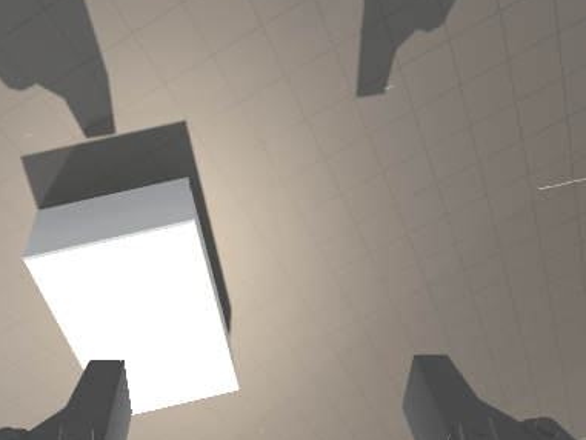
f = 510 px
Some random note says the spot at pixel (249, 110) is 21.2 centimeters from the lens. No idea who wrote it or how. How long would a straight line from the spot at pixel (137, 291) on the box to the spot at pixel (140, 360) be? approx. 3.4 centimeters
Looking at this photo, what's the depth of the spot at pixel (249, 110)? approx. 17.4 centimeters
